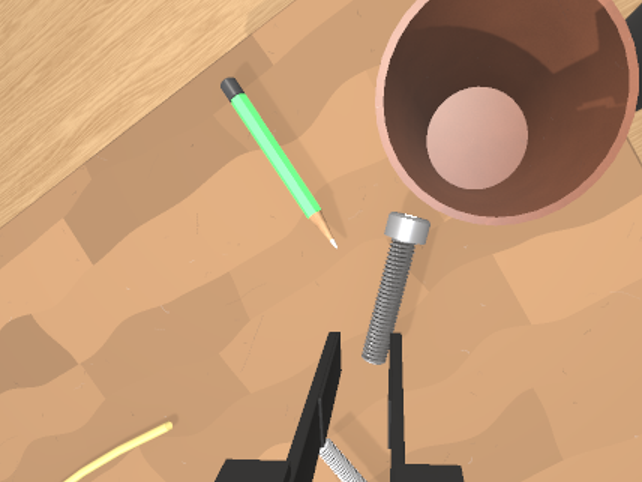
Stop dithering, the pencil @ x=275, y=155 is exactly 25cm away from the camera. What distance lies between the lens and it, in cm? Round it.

25

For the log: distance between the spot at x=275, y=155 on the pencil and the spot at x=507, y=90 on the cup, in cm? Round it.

14

